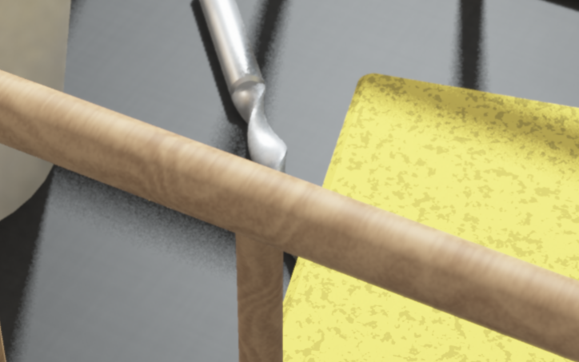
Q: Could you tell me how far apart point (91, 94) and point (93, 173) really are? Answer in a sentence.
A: I get 193 mm.
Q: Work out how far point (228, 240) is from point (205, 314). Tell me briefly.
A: Just about 21 mm.
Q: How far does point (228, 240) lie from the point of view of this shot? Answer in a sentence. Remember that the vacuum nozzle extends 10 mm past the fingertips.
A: I'd estimate 392 mm.
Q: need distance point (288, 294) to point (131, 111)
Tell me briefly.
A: Close to 93 mm.
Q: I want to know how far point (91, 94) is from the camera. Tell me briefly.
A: 424 mm.
